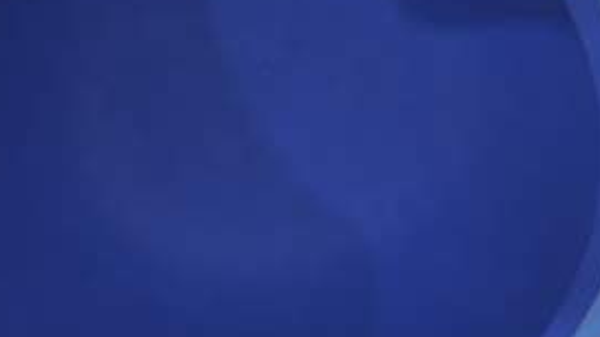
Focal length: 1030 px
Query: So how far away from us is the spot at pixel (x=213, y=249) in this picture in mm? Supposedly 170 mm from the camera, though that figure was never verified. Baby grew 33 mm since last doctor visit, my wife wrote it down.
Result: I'd say 132 mm.
